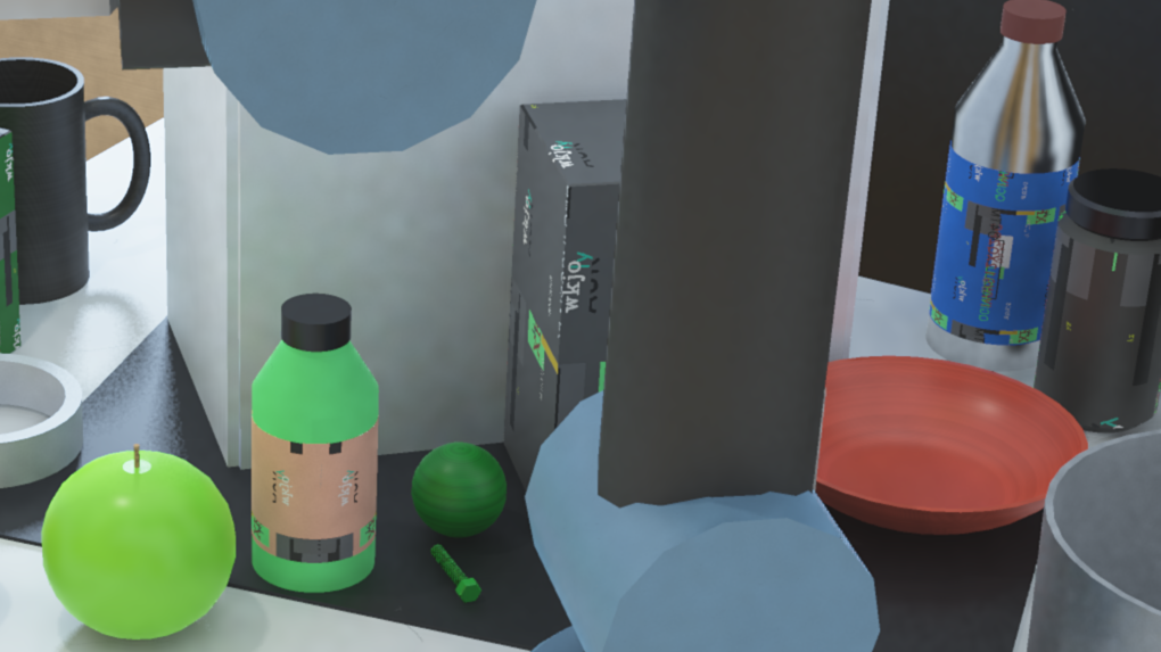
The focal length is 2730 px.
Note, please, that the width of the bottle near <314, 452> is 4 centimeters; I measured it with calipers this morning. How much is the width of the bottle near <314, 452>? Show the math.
Real span = 4.0 cm (your figure)
No estimate is needed, so the answer is 4.0 cm.
